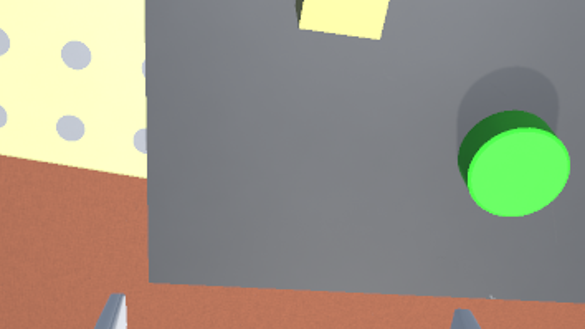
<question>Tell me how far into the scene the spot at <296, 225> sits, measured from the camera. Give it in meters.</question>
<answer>0.385</answer>
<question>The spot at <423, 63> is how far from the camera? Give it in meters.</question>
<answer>0.35</answer>
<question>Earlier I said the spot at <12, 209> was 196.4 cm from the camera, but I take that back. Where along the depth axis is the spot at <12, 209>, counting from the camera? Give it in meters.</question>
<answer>1.11</answer>
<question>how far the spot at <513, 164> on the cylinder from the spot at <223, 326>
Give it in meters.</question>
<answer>0.93</answer>
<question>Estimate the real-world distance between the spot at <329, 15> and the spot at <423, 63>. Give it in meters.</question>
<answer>0.063</answer>
